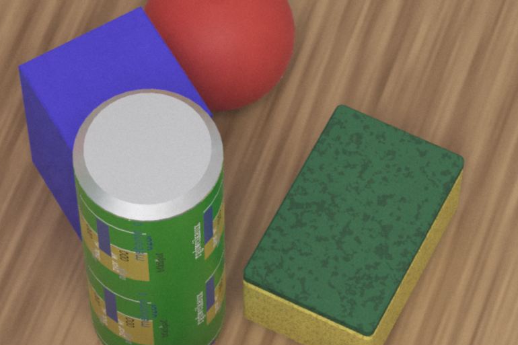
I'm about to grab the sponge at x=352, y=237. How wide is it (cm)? 6.3
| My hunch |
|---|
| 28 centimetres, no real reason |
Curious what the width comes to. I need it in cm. 6.3
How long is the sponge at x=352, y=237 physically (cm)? 9.2
